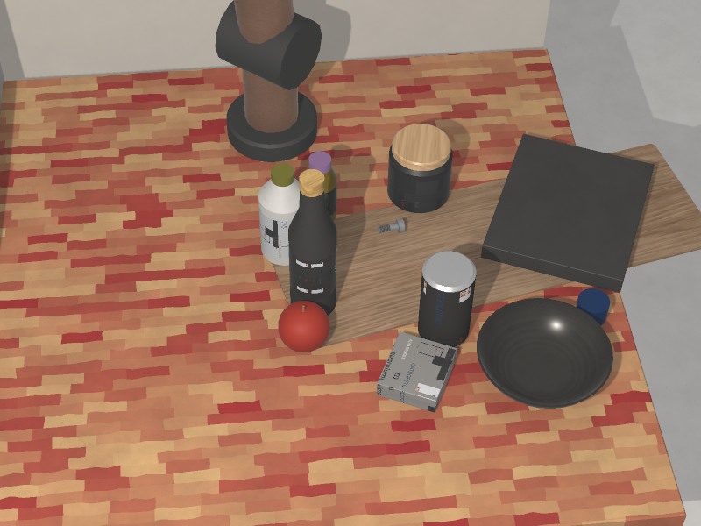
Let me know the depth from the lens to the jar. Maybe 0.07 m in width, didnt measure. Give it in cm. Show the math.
True size ~ 8.4 cm
Opposite edges: (388, 166), (450, 170)
Size in the image = sqrt((450 - 388)**2 + (170 - 166)**2) = 62 px
Focal length ~ 1400 px
Depth = focal length * true size / size in the image = 1400 * 8.4 / 62 = 189.7 cm
